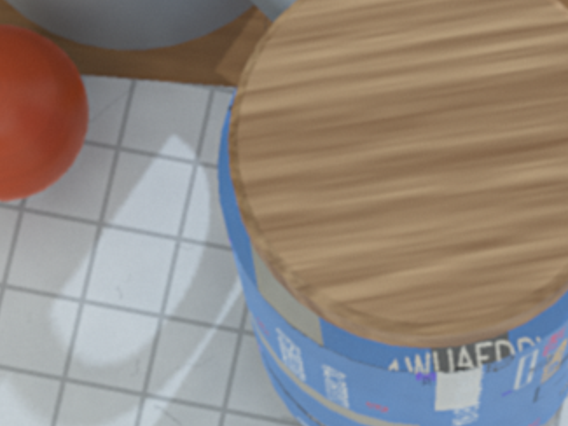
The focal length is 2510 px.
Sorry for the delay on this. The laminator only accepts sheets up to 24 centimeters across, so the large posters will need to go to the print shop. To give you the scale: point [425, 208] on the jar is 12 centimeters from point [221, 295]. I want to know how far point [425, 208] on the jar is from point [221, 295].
According to the information above, 12 centimeters.
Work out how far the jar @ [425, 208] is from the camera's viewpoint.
The camera is 36 centimeters from the jar @ [425, 208].
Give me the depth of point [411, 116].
Depth: 36 centimeters.
